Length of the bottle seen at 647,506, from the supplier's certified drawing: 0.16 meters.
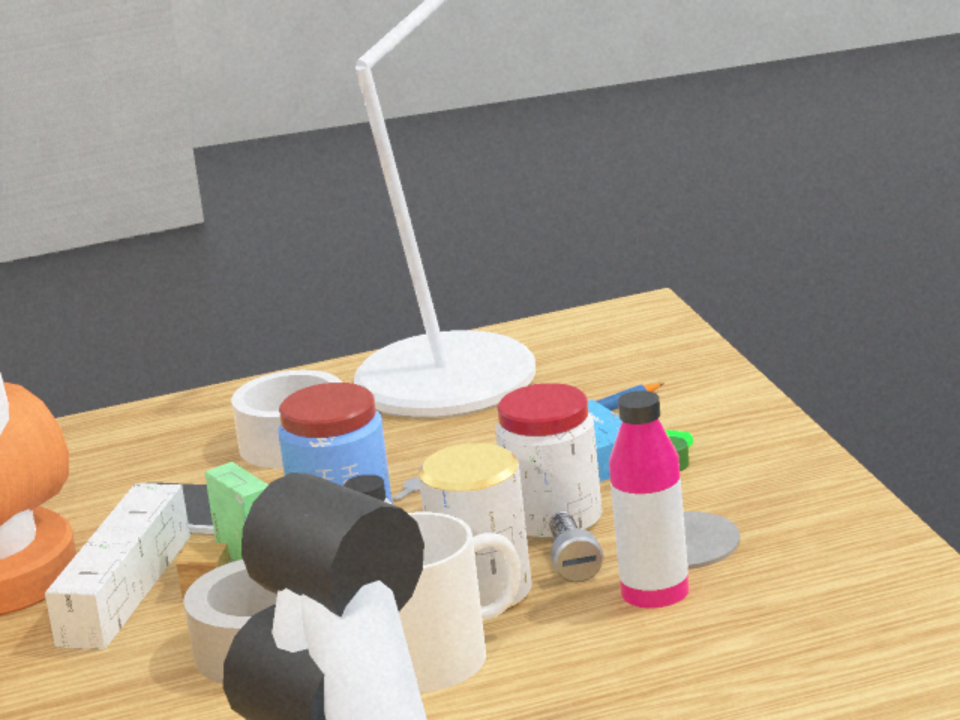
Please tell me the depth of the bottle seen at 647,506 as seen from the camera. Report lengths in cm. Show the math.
Physical size = 16.0 cm (from the question)
Endpoints: (638, 390), (656, 606)
Size in pixels = √((656 - 638)² + (606 - 390)²) = 217 px
Focal length ≈ 2620 px
Distance from the camera = focal length · physical size / size in pixels = 2620 · 16.0 / 217 = 193.2 cm
